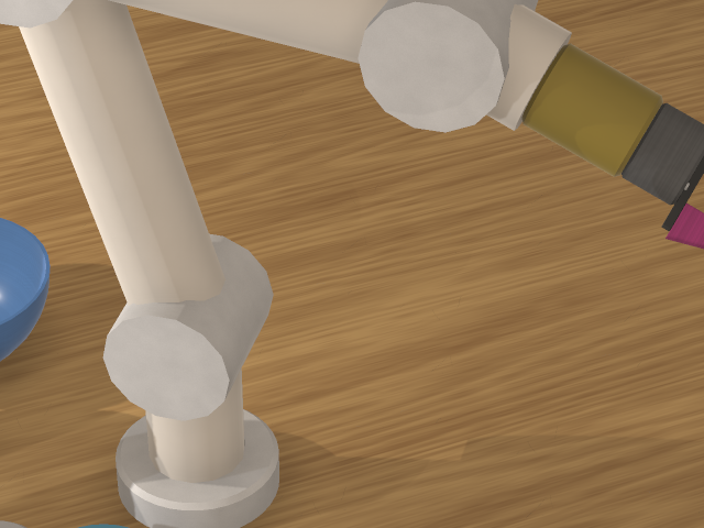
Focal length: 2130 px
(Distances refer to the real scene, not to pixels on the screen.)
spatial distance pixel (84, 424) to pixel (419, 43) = 0.52 m.
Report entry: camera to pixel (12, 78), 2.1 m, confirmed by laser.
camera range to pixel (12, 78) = 2.1 m.
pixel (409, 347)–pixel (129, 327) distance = 0.35 m.
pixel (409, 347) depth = 1.76 m.
